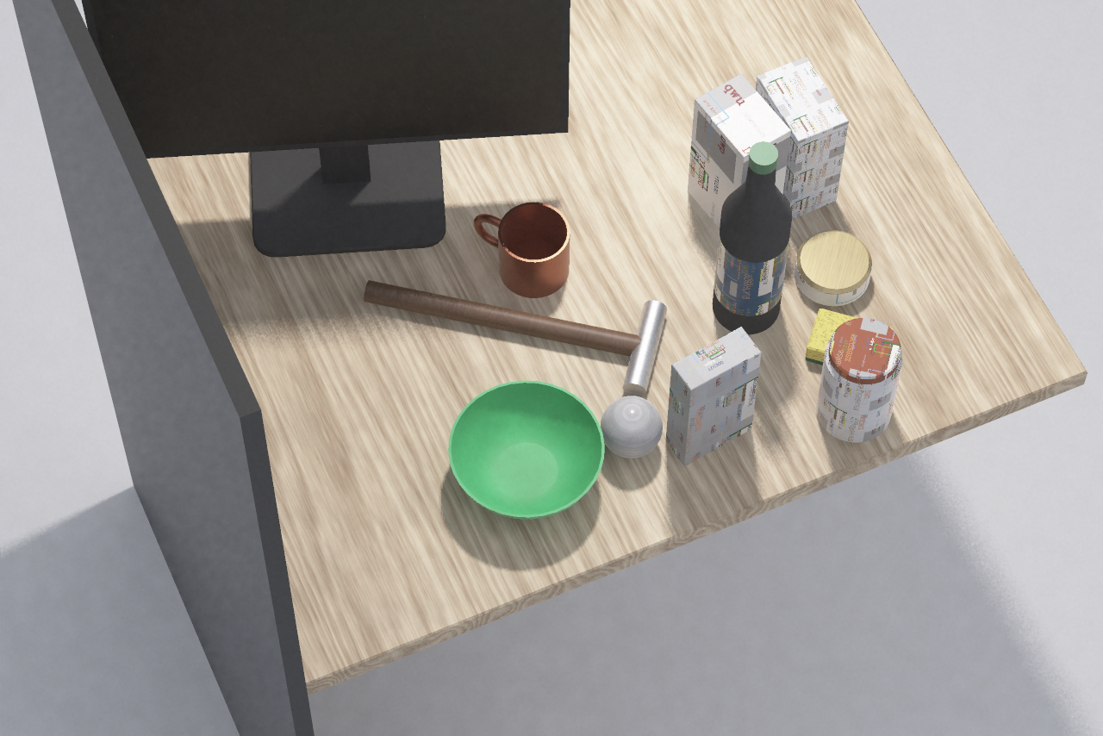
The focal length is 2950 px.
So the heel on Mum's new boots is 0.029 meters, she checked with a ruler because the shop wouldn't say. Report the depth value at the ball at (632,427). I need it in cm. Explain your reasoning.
Physical size ≈ 6.6 cm
Edge pixels: (601, 427), (662, 427)
Size in pixels = 662 - 601 = 61 px
Distance = focal length · physical size / size in pixels = 2950 · 6.6 / 61 = 319.2 cm
